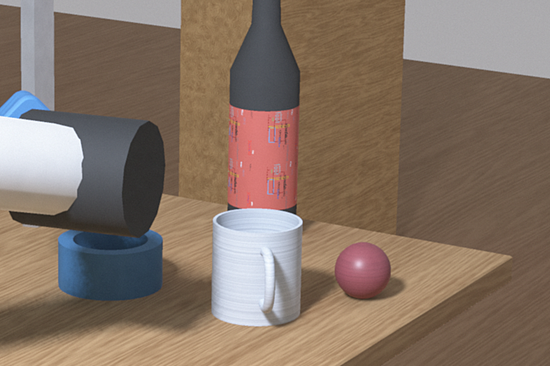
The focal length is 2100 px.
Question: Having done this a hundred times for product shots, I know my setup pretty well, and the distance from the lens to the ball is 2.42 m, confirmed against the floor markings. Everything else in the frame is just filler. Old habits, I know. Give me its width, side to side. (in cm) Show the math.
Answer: Distance from the camera = 242.0 cm, as given
Endpoints: (334, 270), (390, 270)
Apparent size = 390 - 334 = 56 px
Real size = distance from the camera × apparent size / focal length = 242.0 × 56 / 2100 = 6.5 cm
